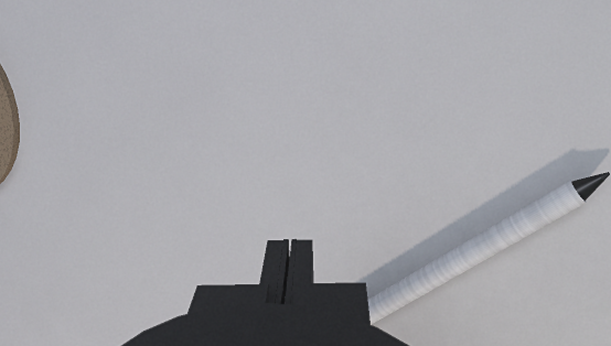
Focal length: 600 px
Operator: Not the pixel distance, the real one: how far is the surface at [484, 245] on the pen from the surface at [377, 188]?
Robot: 4.8 cm
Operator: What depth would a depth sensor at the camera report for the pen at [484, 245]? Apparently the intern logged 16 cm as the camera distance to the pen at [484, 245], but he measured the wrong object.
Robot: 22.6 cm
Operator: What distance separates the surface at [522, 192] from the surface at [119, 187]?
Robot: 18.2 cm
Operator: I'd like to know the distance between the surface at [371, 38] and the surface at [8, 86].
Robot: 17.6 cm
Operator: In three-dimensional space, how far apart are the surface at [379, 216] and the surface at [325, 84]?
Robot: 5.9 cm
